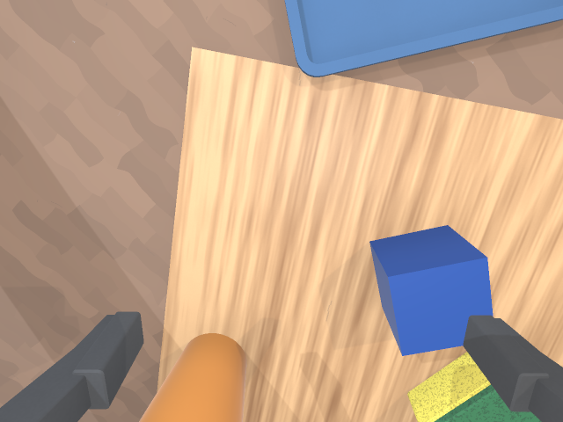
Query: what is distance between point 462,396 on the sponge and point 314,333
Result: Approx. 10.2cm
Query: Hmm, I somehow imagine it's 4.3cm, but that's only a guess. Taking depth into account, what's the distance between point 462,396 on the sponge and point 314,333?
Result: Approx. 10.2cm
